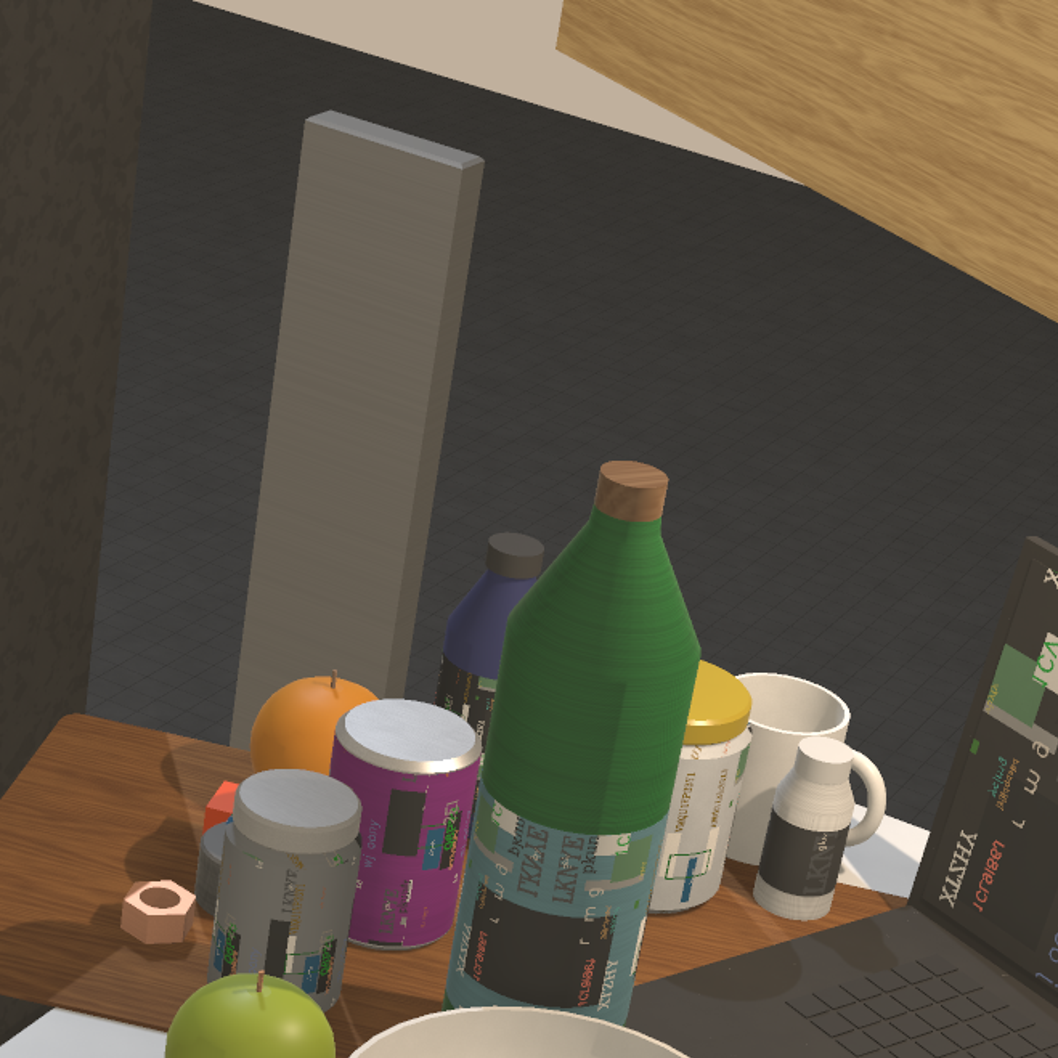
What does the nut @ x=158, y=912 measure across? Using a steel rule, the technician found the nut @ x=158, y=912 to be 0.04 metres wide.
0.04 metres
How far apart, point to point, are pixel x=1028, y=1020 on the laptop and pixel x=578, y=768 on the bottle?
0.39 metres
